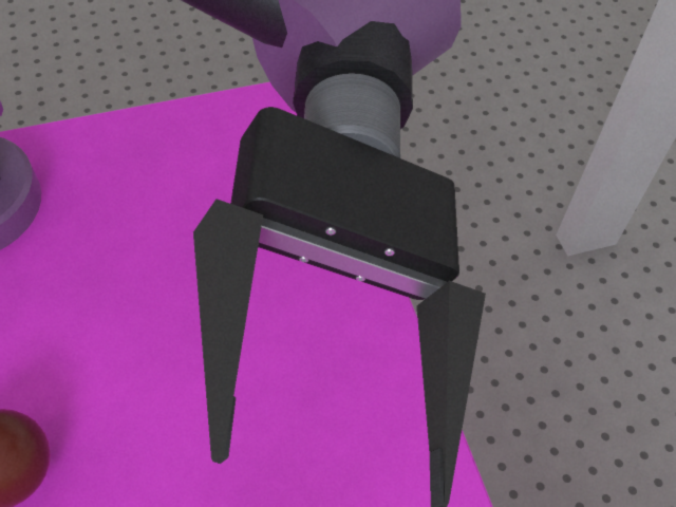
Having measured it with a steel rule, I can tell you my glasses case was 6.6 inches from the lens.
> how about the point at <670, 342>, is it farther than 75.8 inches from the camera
Nope
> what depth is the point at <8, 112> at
67.1 inches
